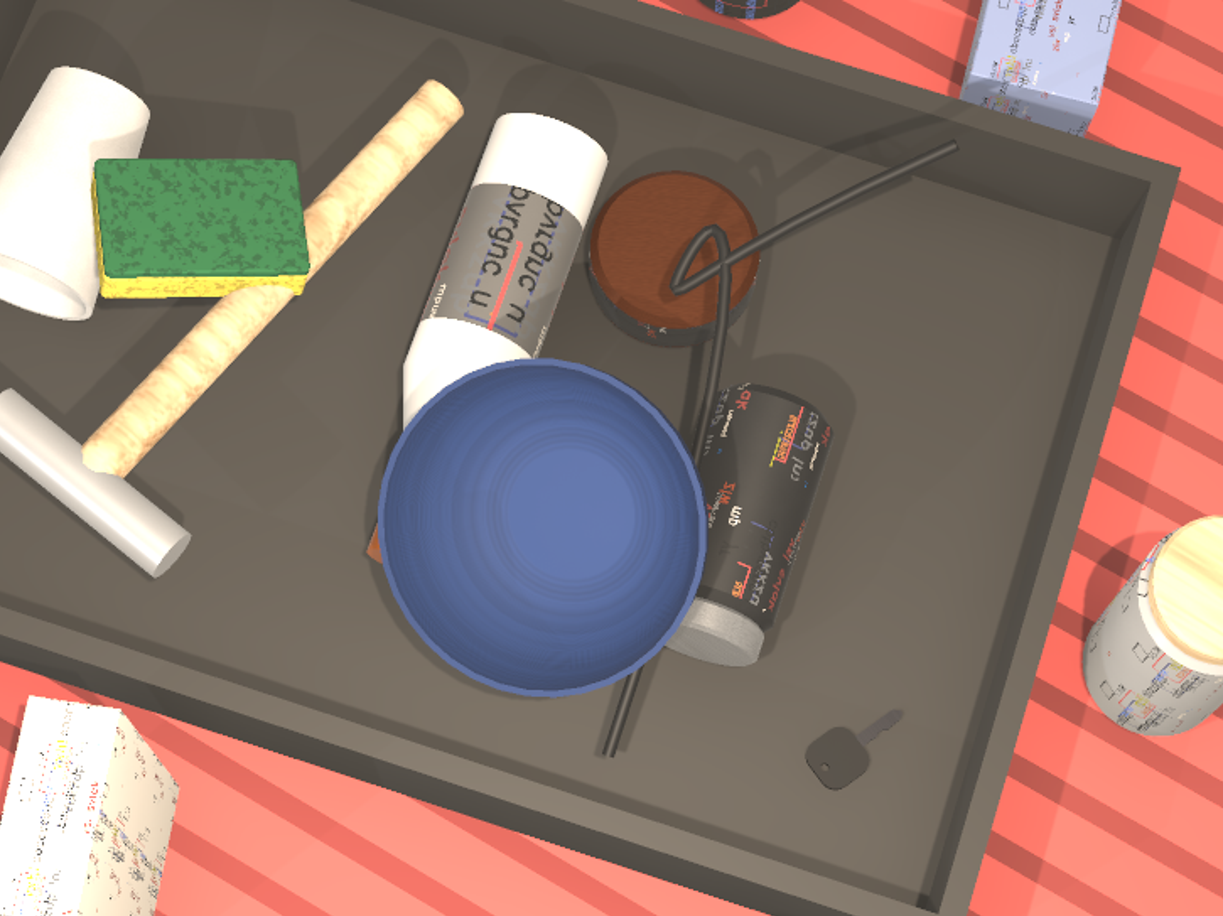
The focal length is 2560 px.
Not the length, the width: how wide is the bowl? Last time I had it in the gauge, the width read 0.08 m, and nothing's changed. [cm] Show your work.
Real span ~ 8.0 cm (given)
There's nothing to calculate: the width is 8.0 cm.
